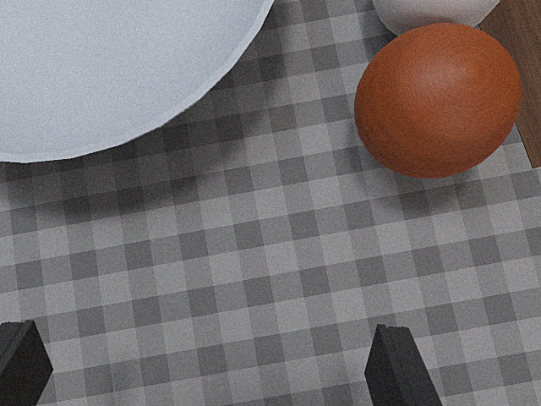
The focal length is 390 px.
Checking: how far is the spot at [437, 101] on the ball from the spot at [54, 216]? 16.3 cm
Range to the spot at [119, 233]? 17.1 cm
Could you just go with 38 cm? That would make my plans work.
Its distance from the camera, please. 17.1 cm
